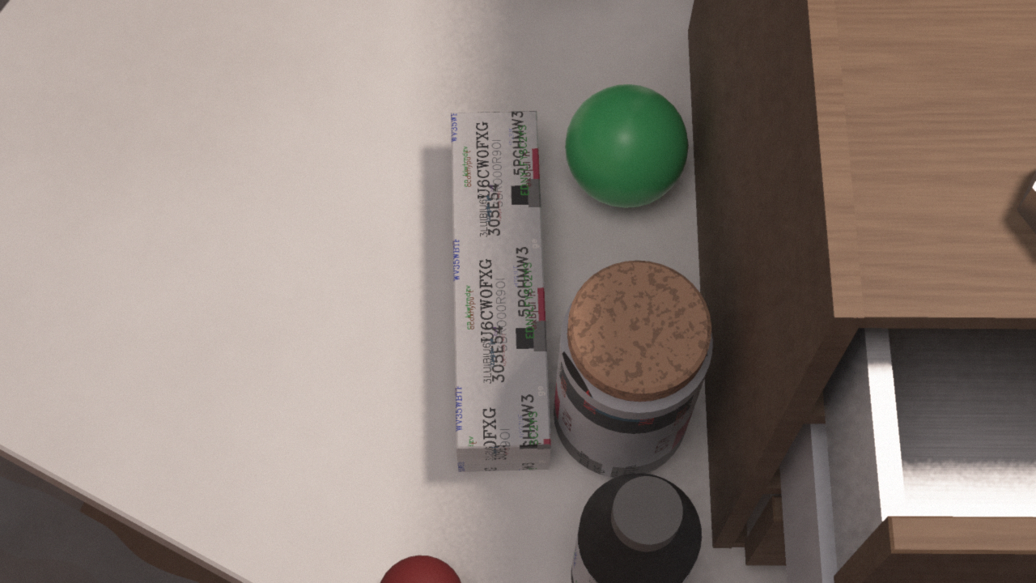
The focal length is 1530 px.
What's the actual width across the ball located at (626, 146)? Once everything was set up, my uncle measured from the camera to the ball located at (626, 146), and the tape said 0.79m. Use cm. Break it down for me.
Distance from the camera = 79.0 cm (as stated)
Endpoints: (566, 137), (687, 154)
Apparent span = √((687 - 566)² + (154 - 137)²) = 122 px
True span = distance from the camera · apparent span / focal length = 79.0 · 122 / 1530 = 6.3 cm
